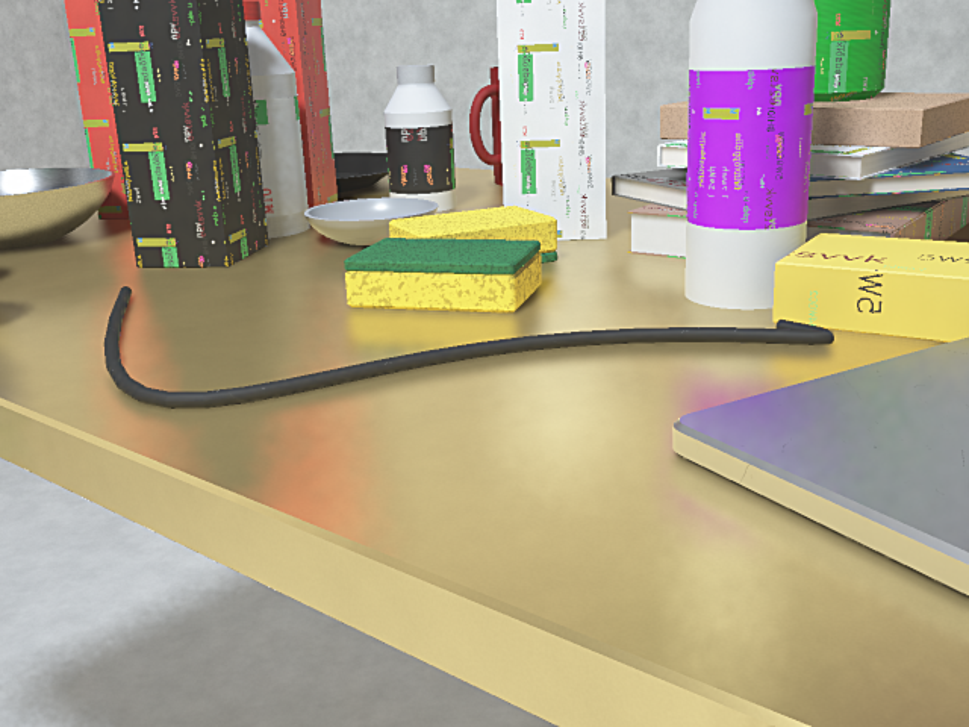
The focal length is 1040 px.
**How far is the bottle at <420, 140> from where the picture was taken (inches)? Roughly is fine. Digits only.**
32

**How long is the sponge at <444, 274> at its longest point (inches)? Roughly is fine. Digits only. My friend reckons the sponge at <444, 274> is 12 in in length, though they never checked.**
4

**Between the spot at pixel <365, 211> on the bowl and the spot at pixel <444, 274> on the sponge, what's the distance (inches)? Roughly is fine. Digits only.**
10

